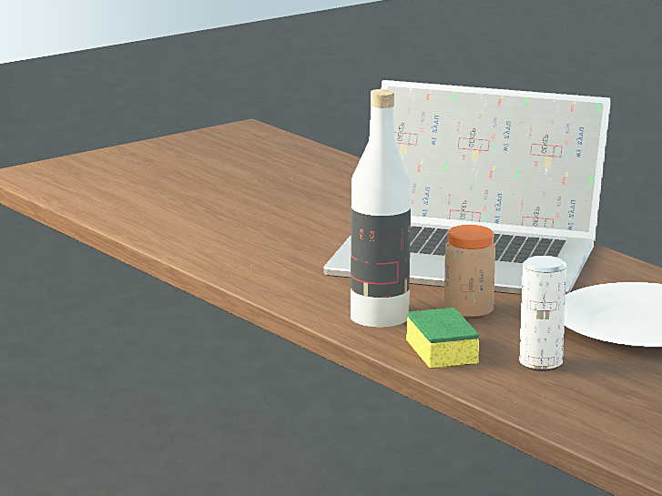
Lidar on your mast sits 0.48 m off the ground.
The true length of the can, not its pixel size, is 0.14 m.
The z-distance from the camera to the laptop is 3.21 m.
